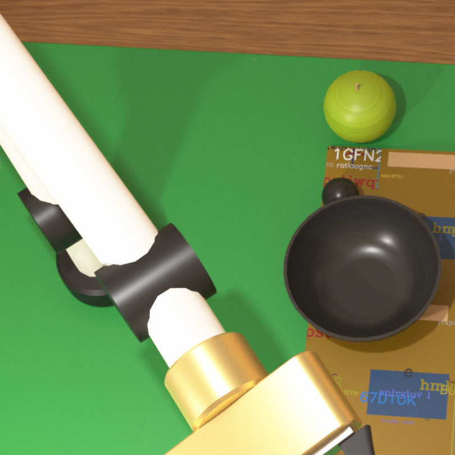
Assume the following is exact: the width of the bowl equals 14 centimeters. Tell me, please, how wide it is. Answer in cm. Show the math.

True size = 14.0 cm (as stated)
Answer: 14.0 cm
